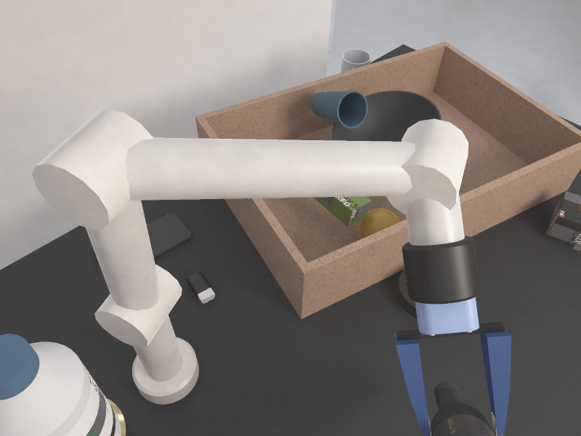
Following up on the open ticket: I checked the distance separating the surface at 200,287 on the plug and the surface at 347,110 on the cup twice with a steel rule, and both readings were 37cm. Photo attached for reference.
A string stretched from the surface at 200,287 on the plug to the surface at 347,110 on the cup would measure 37cm.
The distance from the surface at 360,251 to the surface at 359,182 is 25cm.
